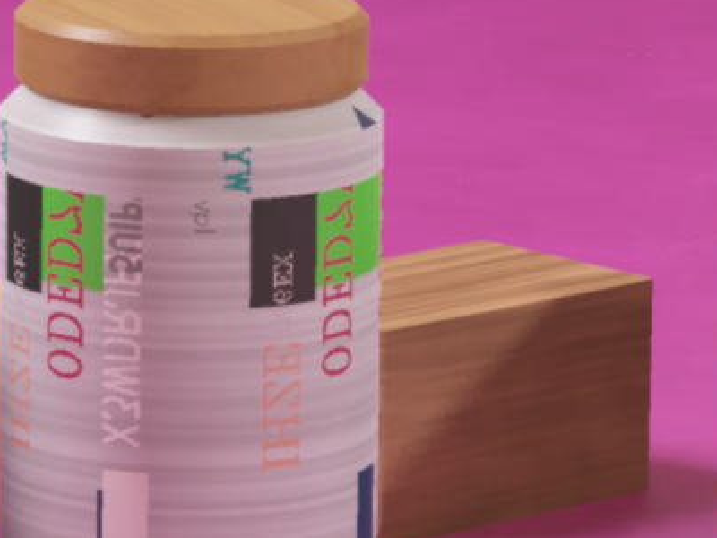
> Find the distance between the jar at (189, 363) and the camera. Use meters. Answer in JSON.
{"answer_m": 1.38}
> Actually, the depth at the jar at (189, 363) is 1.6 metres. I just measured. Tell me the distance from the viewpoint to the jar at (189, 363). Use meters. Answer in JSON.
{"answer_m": 1.6}
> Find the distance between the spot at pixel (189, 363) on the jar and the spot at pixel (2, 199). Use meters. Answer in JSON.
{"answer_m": 0.06}
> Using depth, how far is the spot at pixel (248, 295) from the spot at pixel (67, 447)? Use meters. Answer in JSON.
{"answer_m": 0.05}
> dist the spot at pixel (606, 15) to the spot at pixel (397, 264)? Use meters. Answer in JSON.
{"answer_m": 0.65}
